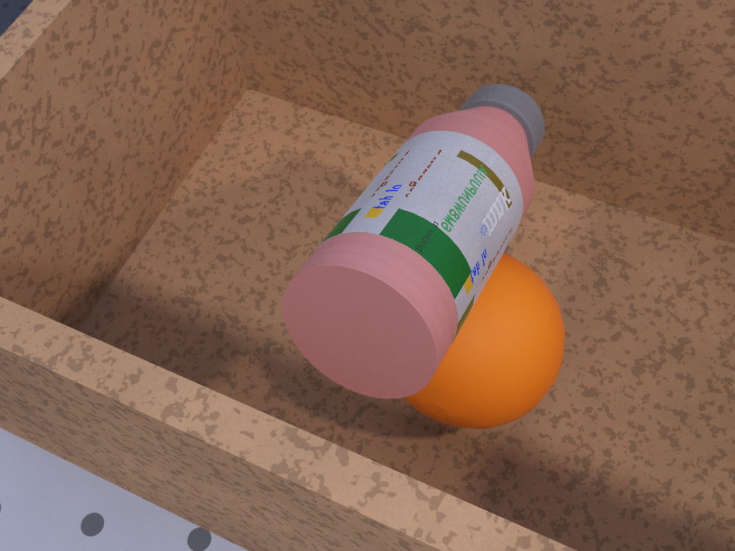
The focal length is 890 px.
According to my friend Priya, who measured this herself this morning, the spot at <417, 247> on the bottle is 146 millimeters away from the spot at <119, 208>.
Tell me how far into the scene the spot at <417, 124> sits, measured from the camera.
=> 332 millimeters
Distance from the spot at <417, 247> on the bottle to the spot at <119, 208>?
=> 146 millimeters
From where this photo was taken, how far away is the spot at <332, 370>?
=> 213 millimeters
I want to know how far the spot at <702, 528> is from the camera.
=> 261 millimeters
